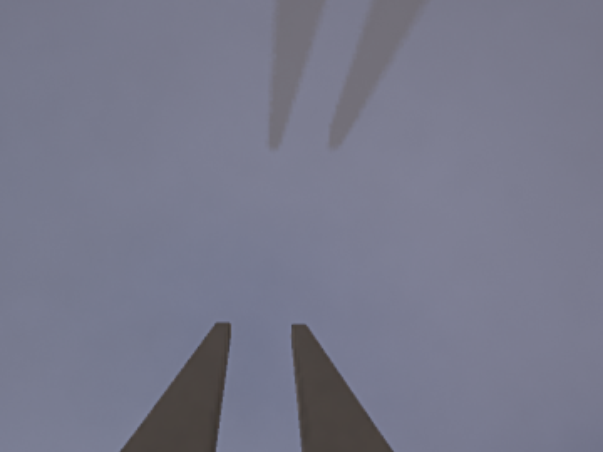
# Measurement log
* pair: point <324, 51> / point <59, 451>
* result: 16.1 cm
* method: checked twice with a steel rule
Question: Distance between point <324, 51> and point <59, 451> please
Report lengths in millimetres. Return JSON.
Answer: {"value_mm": 161}

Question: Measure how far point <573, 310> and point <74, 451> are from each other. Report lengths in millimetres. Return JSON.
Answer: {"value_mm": 172}

